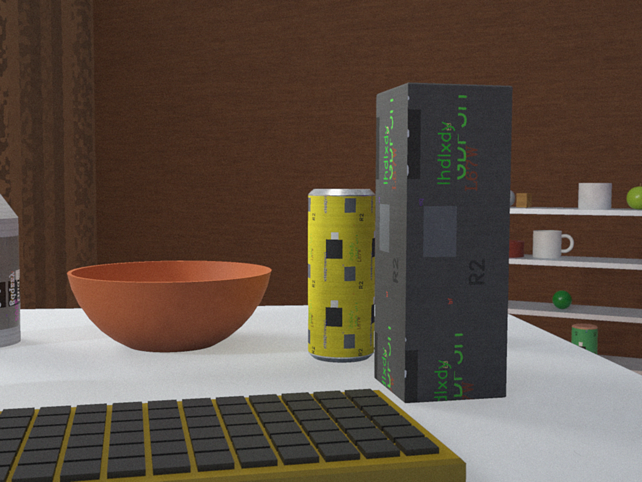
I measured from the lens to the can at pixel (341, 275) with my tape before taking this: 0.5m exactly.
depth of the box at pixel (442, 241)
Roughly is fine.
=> The depth is 0.41m.
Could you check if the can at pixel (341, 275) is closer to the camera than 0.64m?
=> yes
